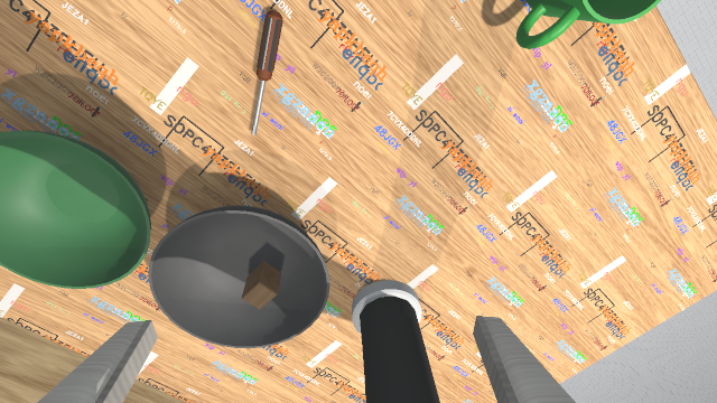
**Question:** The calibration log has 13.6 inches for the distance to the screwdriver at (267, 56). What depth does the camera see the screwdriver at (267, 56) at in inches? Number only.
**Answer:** 13.6

